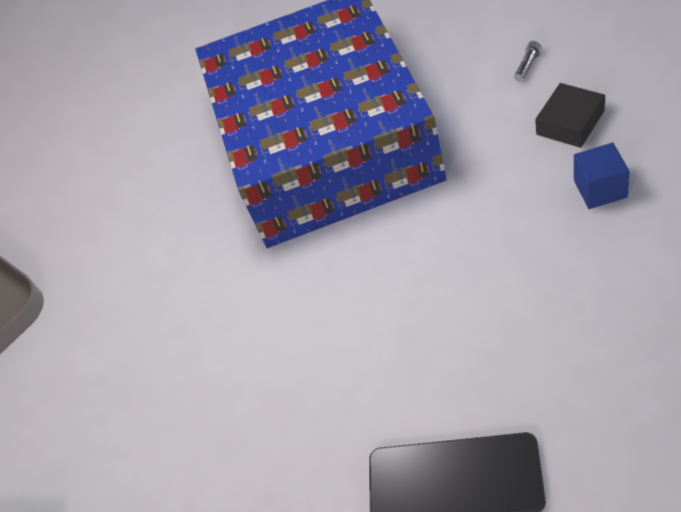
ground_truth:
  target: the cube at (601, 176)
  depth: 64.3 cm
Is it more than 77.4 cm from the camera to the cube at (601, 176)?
no
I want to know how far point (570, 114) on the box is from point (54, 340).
It comes to 46.3 cm.
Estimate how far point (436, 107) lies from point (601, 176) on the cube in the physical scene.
Straight line: 18.8 cm.
